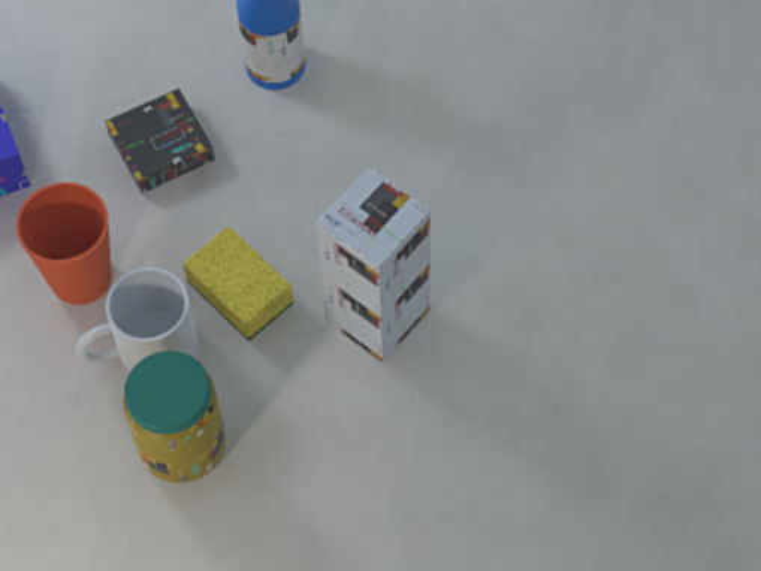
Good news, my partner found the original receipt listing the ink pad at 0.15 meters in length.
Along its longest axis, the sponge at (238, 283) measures 0.1 meters.
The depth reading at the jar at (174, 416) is 1.69 meters.
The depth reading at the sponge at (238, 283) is 1.86 meters.
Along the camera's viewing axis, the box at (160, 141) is 1.94 meters out.
